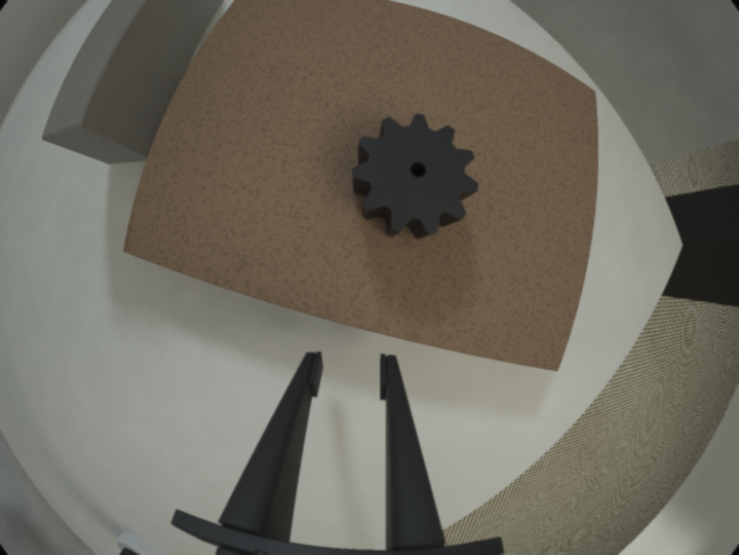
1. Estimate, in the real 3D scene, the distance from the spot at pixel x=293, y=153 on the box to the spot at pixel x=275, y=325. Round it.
0.09 m
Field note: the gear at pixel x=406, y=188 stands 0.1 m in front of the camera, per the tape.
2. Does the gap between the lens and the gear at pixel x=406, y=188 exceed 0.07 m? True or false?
True
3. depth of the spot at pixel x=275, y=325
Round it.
0.16 m
